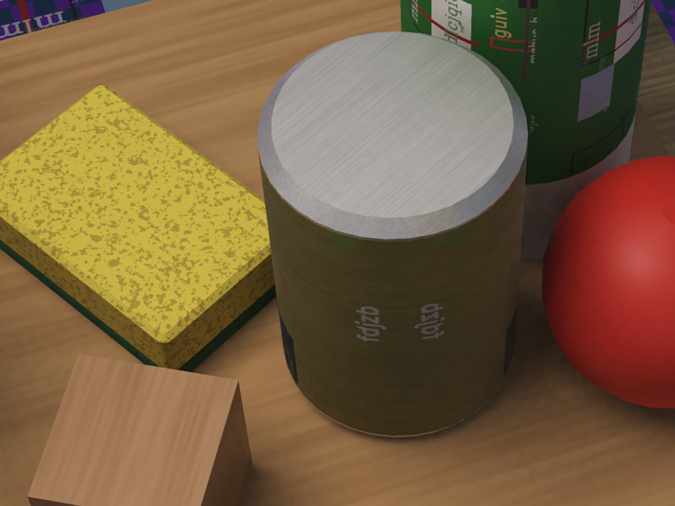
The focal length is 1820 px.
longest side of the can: 126 mm
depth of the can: 477 mm
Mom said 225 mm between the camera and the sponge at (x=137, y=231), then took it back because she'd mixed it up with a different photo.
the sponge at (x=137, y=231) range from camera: 579 mm
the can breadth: 71 mm
